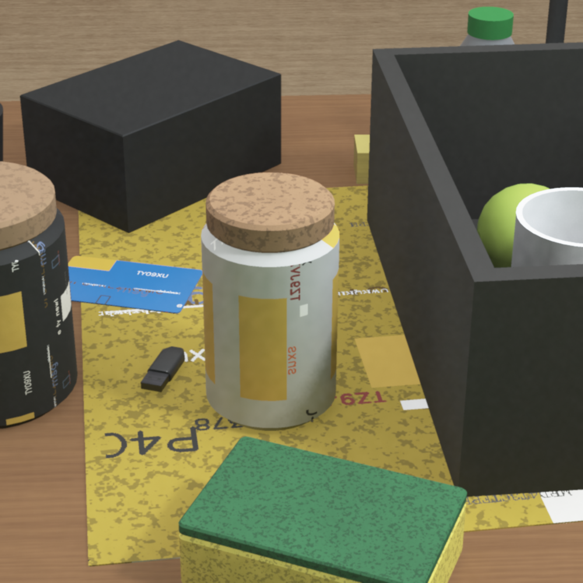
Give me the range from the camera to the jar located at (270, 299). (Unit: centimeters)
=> 68.5 cm
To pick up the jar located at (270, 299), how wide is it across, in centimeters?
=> 6.8 cm
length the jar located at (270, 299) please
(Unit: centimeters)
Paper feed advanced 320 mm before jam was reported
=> 13.2 cm
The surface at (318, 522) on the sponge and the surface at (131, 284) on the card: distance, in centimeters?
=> 29.4 cm
